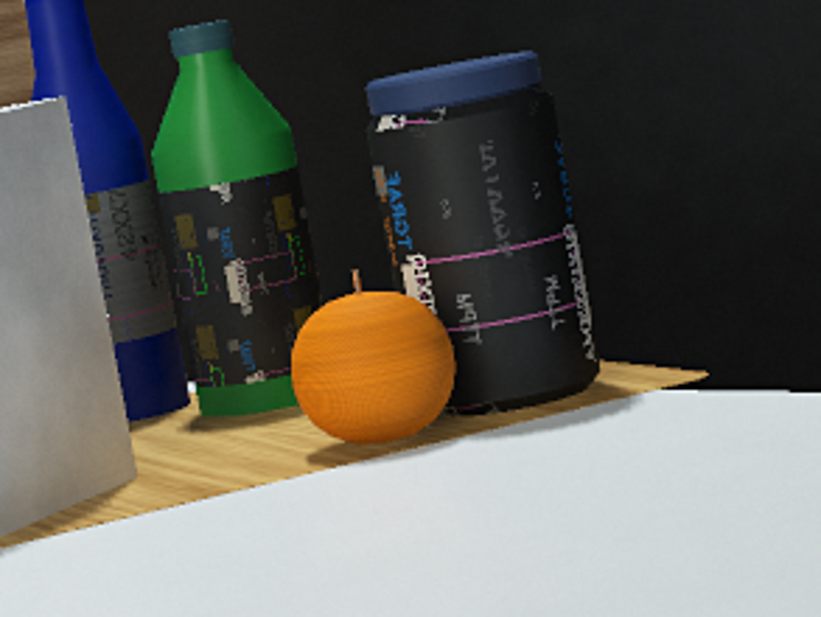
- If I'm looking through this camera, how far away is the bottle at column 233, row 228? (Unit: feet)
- 5ft
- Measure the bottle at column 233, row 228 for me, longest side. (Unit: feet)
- 0.6ft
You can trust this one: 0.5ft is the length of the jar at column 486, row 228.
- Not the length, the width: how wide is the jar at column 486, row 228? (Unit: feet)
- 0.3ft
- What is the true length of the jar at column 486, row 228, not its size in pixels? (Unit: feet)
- 0.5ft
